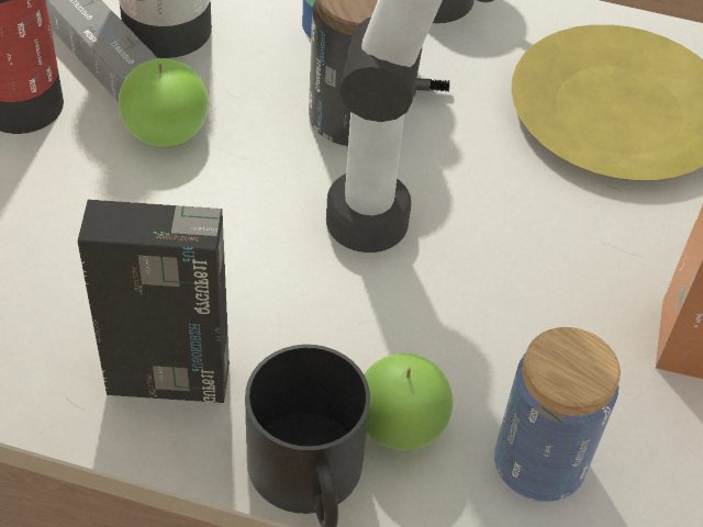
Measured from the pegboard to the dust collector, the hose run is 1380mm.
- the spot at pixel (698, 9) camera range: 2542mm
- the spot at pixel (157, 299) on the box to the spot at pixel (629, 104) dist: 550mm
